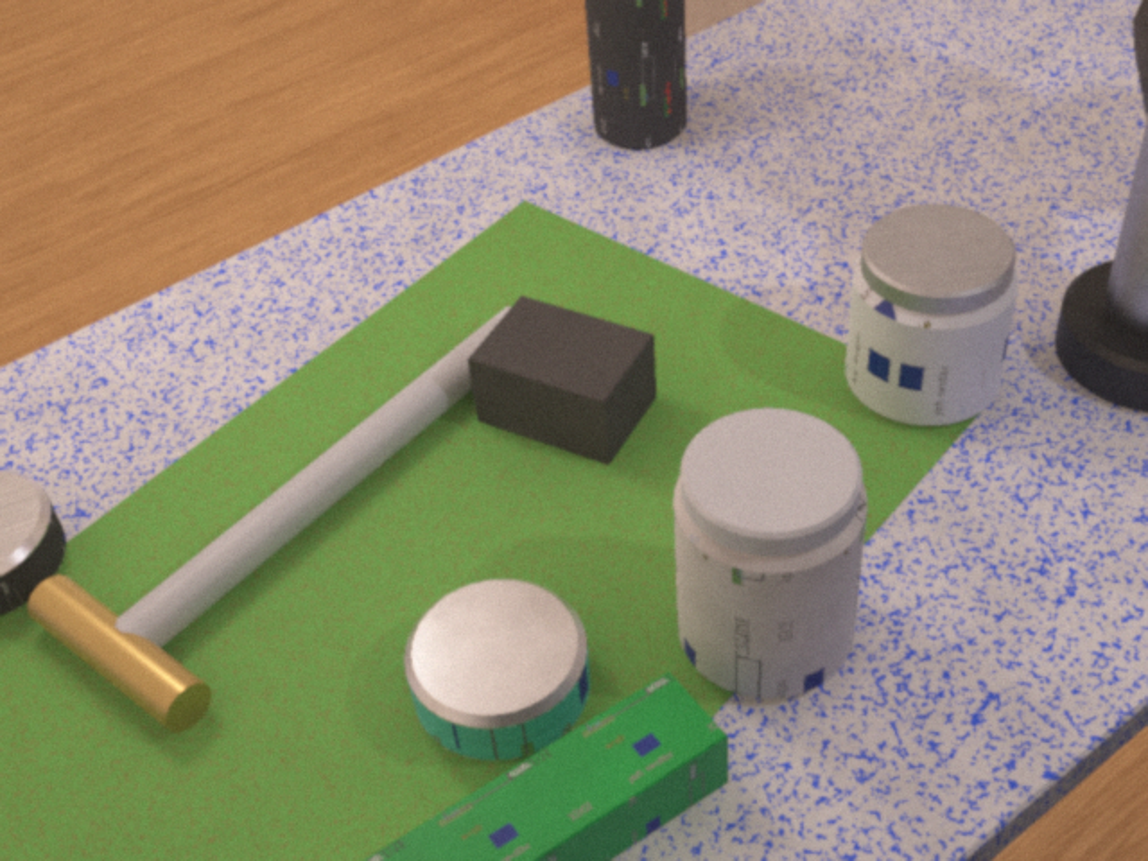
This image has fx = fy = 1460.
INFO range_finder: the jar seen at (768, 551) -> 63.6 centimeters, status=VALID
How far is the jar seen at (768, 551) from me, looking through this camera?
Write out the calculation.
Depth = 63.6 cm (as stated)
Answer: 63.6 cm
